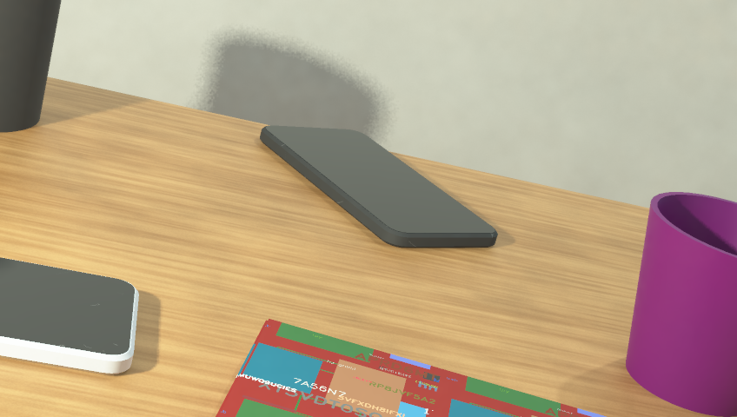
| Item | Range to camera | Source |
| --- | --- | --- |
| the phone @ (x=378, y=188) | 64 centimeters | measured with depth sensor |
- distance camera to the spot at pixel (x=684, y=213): 54.8 centimeters
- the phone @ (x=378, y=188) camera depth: 64 centimeters
